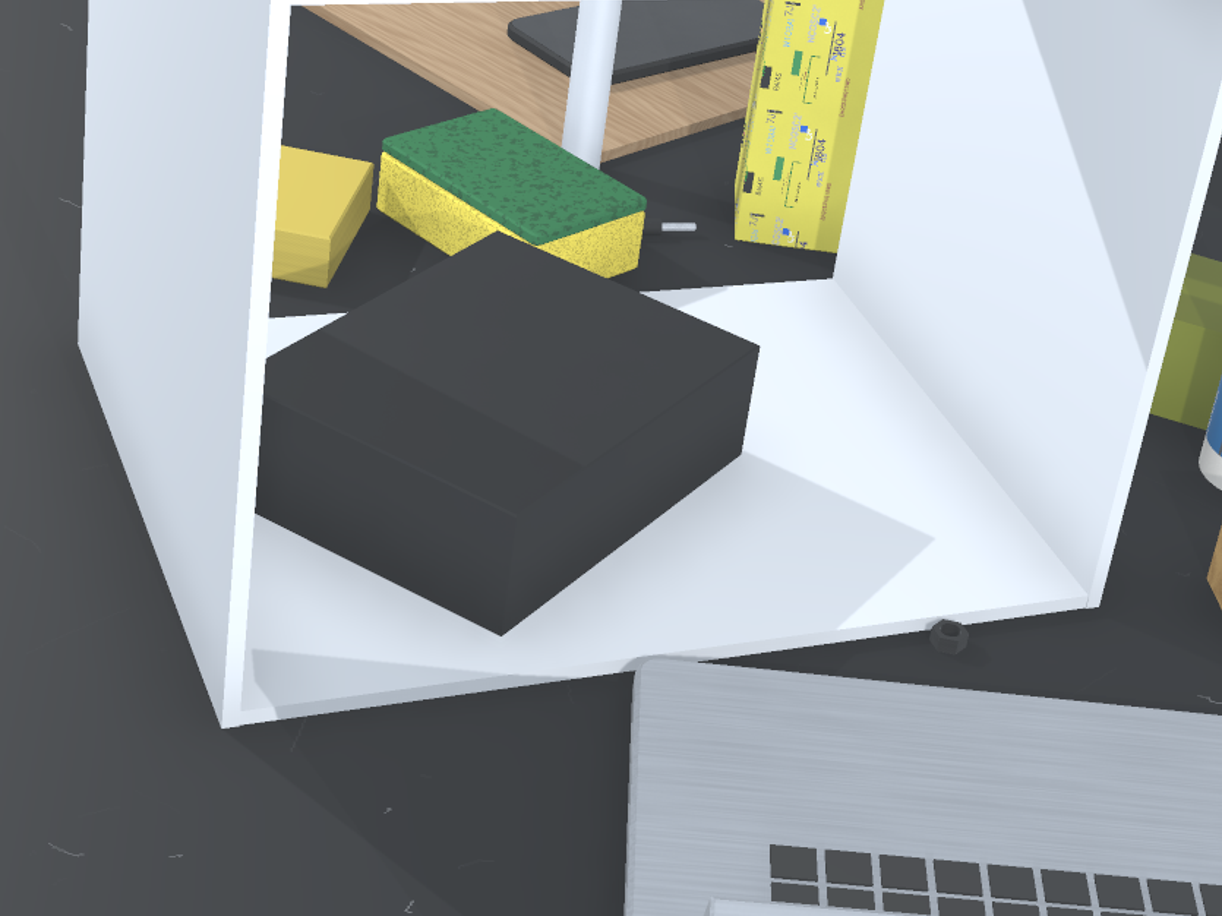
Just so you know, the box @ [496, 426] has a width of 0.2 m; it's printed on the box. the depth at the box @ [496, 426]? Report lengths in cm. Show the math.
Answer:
Physical size ≈ 20.0 cm (as stated)
Opposite edges: (294, 343), (670, 508)
Size in the image = √((670 − 294)² + (508 − 343)²) = 411 px
Focal length ≈ 2710 px
Distance = focal length × physical size / size in the image = 2710 × 20.0 / 411 = 131.9 cm
